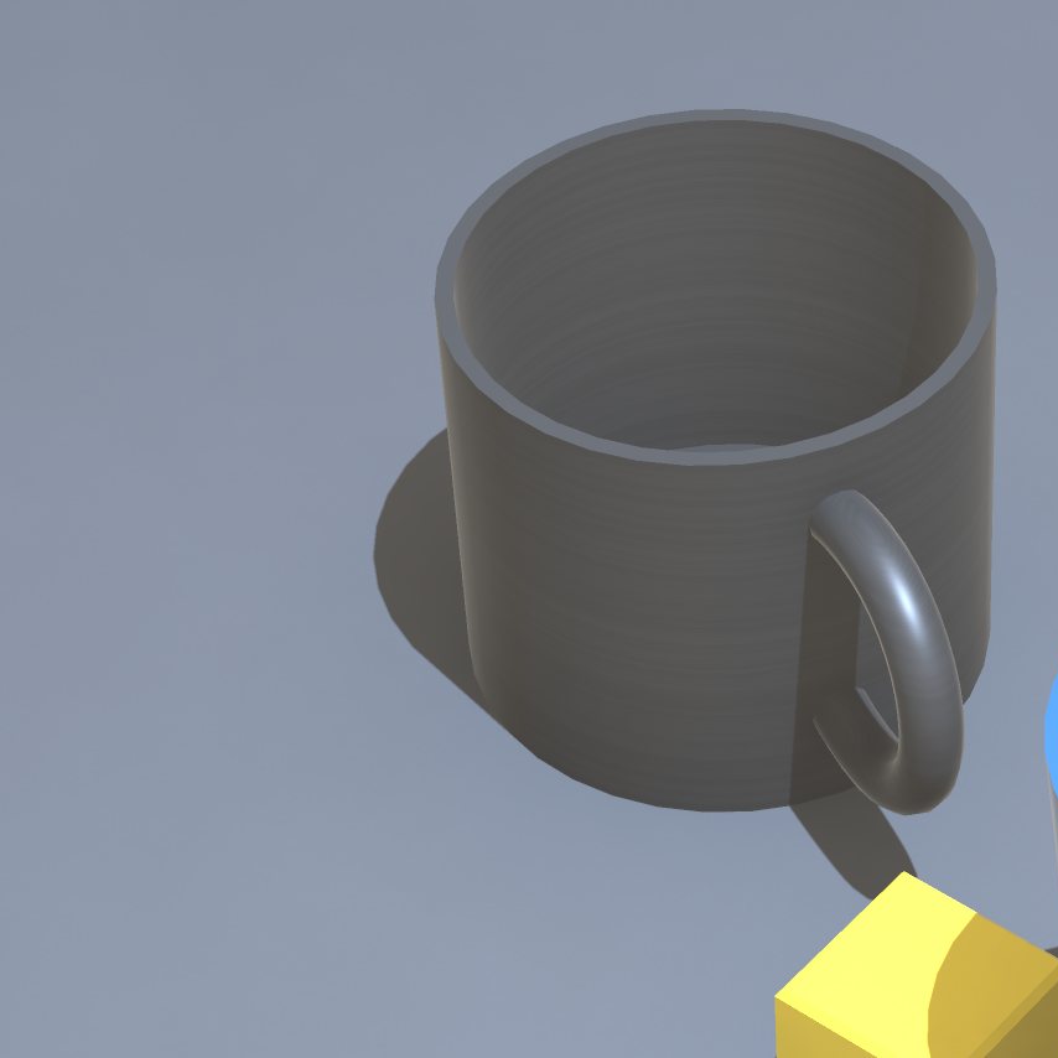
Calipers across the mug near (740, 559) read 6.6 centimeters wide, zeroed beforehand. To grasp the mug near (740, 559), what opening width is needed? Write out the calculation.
Real span ~ 6.6 cm, as given
Answer: 6.6 cm
